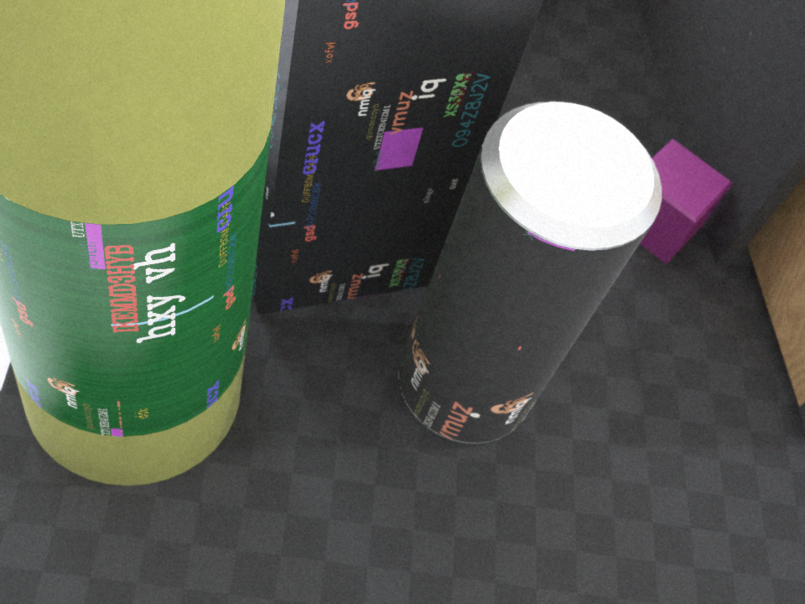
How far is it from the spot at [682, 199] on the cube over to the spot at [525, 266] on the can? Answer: 0.17 meters
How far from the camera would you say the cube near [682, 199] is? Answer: 0.42 meters
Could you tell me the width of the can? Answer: 0.05 meters
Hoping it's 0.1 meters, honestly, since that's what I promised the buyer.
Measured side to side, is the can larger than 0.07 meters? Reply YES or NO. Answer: NO
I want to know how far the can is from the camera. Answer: 0.28 meters
